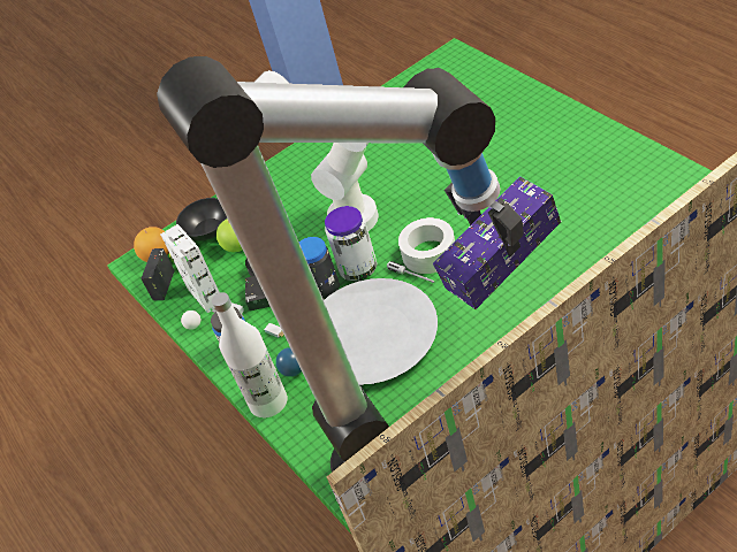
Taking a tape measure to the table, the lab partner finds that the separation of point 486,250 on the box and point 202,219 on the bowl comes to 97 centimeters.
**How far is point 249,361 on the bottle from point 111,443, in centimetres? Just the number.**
153

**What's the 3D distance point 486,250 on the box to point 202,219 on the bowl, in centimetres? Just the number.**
97

